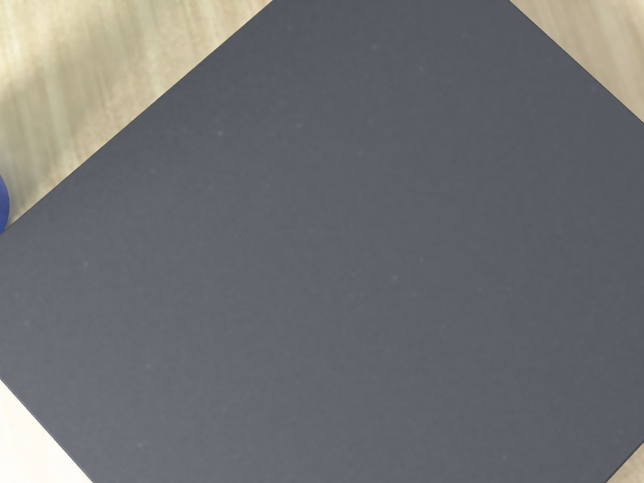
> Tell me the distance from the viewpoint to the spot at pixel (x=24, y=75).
The depth is 41.2 cm.
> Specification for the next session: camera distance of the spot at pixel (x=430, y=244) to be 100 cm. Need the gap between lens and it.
It's 34 cm away.
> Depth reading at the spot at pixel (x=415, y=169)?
Roughly 34.6 cm.
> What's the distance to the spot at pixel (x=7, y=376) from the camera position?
32.5 cm.
